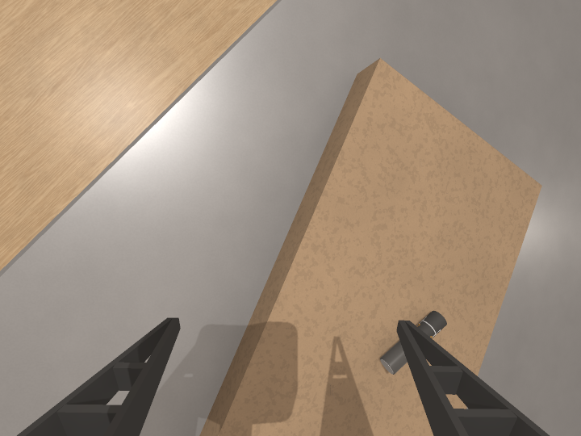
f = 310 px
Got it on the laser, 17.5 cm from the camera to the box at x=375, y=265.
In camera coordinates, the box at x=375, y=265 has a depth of 17.5 cm.
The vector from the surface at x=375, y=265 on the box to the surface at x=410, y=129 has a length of 8 cm.
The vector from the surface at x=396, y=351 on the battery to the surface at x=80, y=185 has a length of 72.3 cm.
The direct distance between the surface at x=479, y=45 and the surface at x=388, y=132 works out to 12.8 cm.
